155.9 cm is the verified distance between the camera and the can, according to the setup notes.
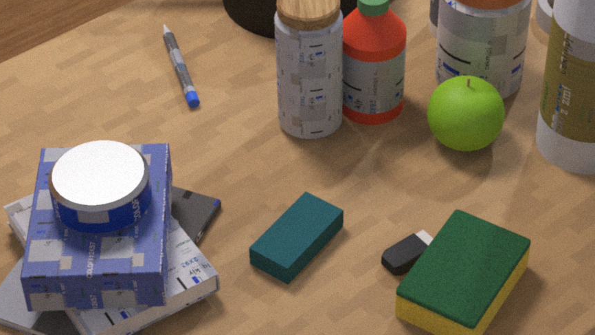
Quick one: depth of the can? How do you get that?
Depth = 155.9 cm (given)
Answer: 155.9 cm
